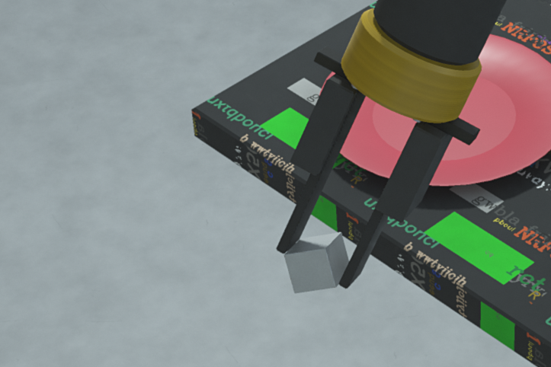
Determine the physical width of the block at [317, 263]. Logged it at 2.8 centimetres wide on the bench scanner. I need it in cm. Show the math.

Real span = 2.8 cm (your figure)
No estimate is needed, so the answer is 2.8 cm.
